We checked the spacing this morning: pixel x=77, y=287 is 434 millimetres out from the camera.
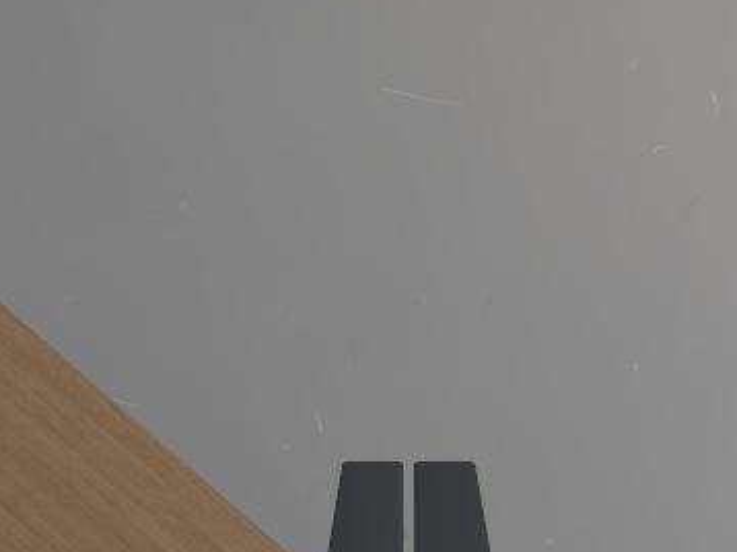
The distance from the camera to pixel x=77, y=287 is 434 millimetres.
